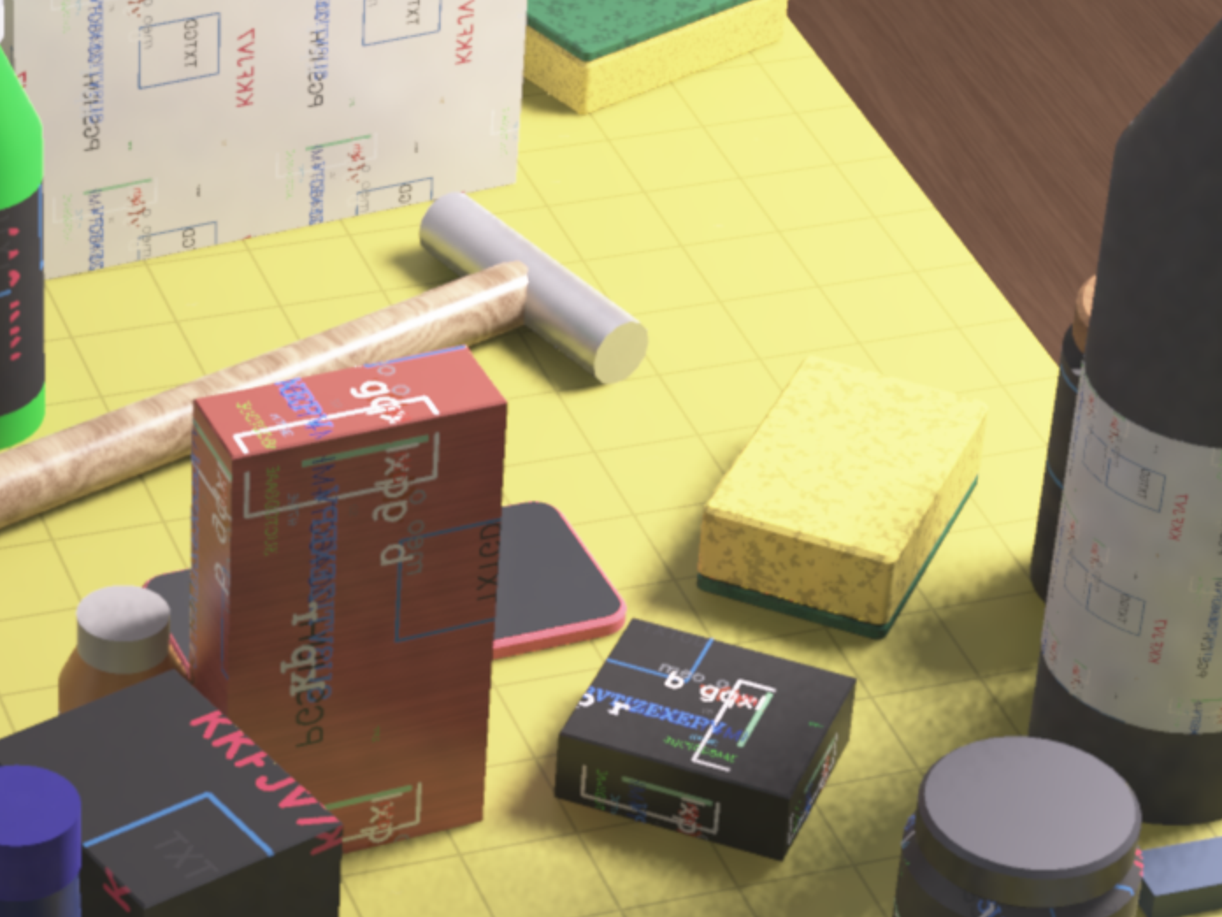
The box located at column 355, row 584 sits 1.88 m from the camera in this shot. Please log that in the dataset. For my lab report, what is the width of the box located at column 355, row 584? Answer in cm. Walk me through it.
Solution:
Depth = 188.0 cm (as stated)
Opposite edges: (189, 596), (495, 600)
Apparent span = sqrt((495 - 189)^2 + (600 - 596)^2) = 306 px
Focal length ≈ 4790 px
Real span = depth * apparent span / focal length = 188.0 * 306 / 4790 = 12.0 cm
